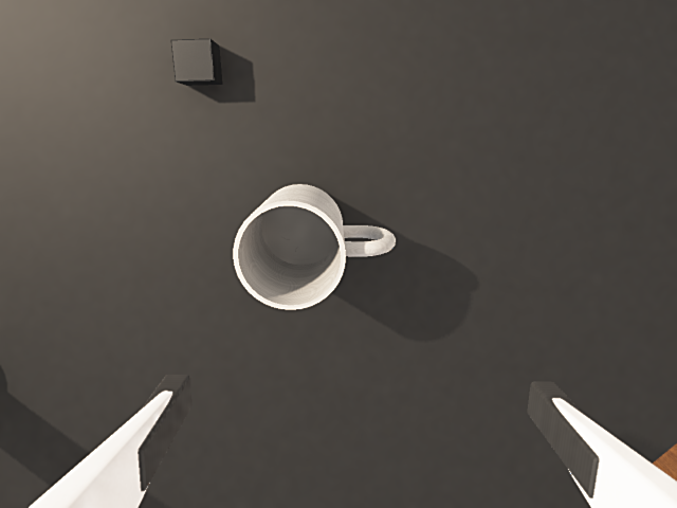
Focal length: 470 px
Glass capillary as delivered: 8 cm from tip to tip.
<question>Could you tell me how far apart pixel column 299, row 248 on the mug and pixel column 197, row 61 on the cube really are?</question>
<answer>16 cm</answer>
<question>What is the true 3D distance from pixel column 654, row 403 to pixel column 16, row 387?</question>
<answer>58.5 cm</answer>
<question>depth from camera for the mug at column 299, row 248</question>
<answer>39.5 cm</answer>
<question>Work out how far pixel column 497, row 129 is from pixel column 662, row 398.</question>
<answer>29.5 cm</answer>
